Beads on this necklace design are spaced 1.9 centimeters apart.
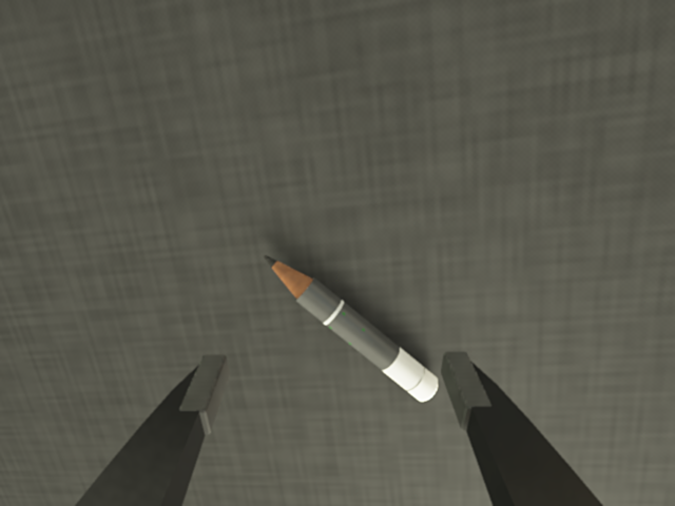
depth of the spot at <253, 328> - 17.2 centimeters.
